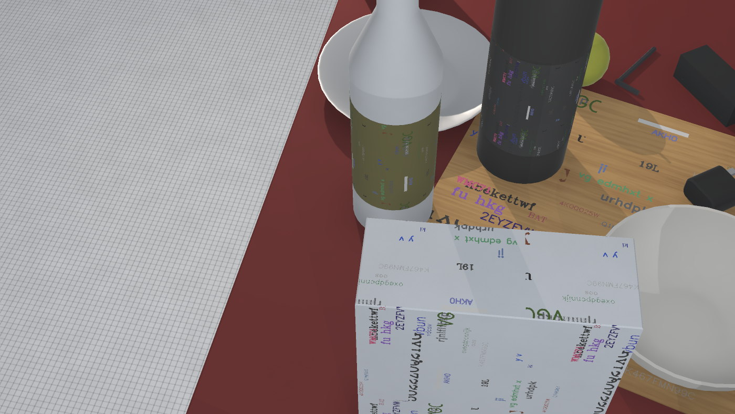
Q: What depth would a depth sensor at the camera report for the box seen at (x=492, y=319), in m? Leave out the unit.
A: 0.522
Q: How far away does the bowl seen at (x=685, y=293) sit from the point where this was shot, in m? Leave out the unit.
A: 0.789
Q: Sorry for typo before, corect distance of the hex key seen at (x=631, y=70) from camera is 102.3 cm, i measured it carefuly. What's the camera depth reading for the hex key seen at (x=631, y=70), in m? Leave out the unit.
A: 1.023
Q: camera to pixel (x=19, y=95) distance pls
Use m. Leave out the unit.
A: 2.314
